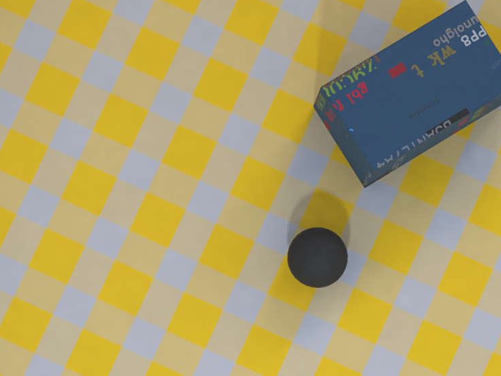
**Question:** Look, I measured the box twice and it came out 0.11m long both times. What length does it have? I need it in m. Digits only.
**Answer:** 0.11

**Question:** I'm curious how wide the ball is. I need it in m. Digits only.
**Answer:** 0.03

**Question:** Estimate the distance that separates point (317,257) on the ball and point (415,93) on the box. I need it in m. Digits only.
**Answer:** 0.11

